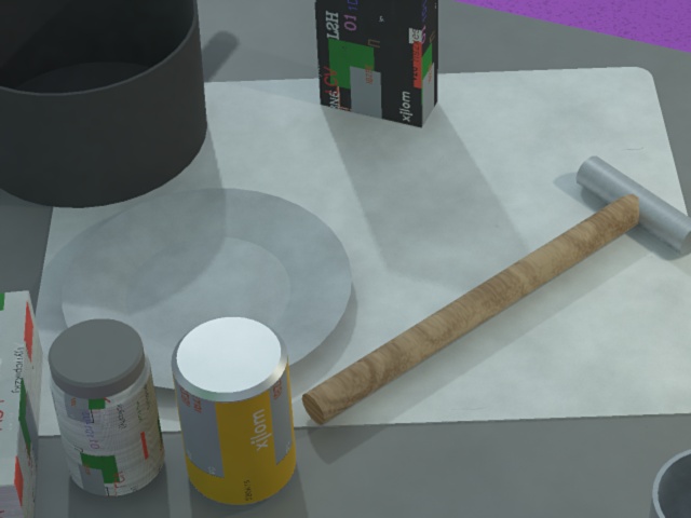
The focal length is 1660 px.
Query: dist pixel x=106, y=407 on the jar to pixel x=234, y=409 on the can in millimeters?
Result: 83 millimeters
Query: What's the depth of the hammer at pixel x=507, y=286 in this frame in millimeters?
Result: 1211 millimeters
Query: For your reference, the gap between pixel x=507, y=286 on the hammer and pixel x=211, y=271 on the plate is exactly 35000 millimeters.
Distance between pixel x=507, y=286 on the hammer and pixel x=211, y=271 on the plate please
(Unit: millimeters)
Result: That 35000 millimeters doesn't fit this picture. I'd estimate 227 millimeters.
